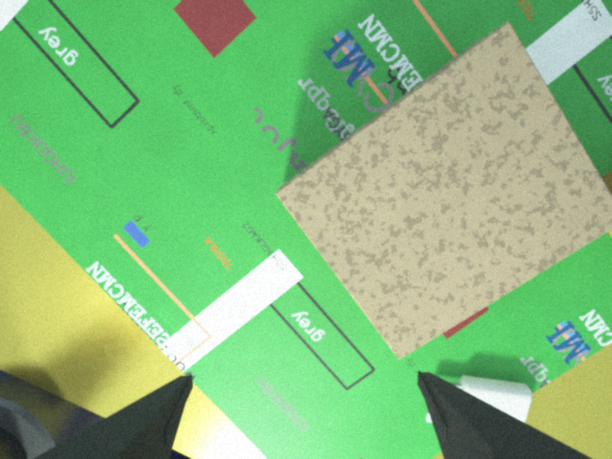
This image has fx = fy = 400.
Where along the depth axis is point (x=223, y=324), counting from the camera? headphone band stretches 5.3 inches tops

Depth: 10.1 inches.

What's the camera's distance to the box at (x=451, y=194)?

I'd say 7.5 inches.

